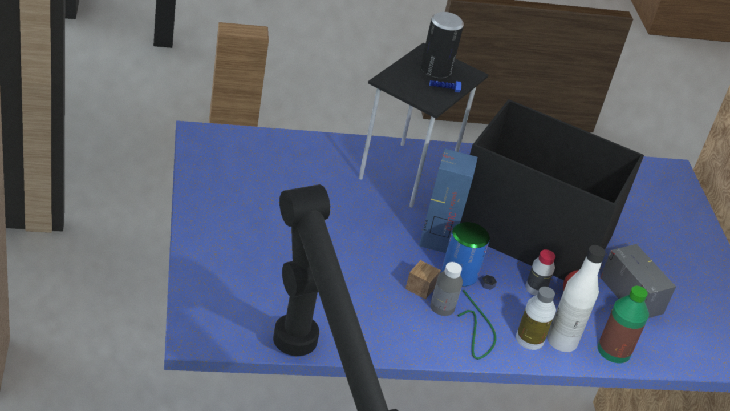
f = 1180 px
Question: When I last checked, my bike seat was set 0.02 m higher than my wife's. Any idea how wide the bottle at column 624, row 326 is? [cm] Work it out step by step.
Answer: Depth ≈ 216.7 cm
Edge pixels: (609, 317), (642, 331)
Size in the image = sqrt((642 - 609)^2 + (331 - 317)^2) = 36 px
True size = depth * size in the image / focal length = 216.7 * 36 / 1180 = 6.6 cm
